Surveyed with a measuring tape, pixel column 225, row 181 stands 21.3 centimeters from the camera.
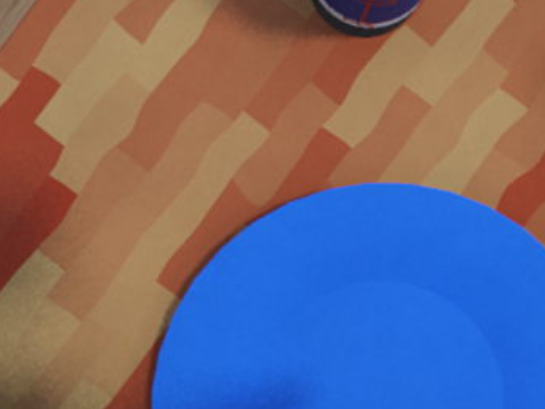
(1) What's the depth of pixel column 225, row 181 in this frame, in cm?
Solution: 21.3
